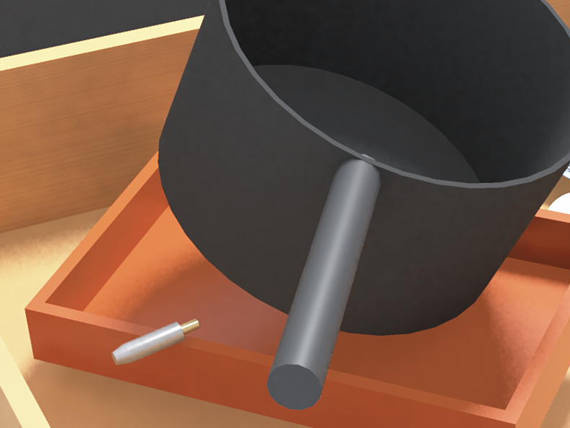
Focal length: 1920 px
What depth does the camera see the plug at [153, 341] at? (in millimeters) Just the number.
976
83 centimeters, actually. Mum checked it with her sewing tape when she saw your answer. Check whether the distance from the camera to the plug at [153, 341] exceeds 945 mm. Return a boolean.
False
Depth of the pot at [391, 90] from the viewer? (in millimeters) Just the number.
932
